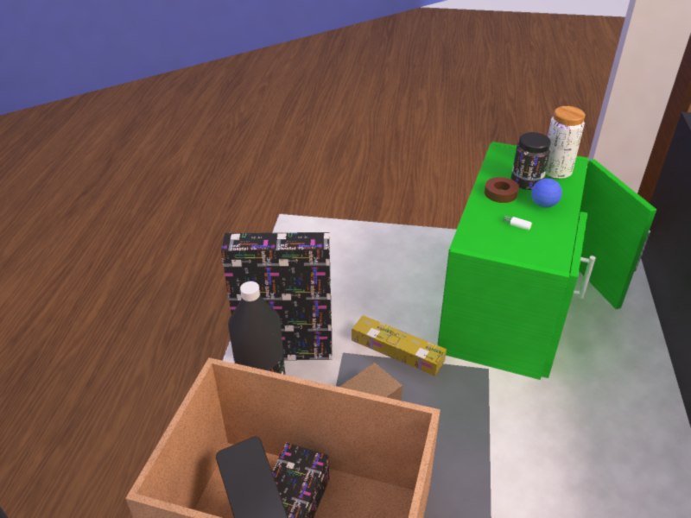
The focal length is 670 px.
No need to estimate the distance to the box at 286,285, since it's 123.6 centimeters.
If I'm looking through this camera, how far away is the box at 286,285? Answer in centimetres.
123.6 centimeters.
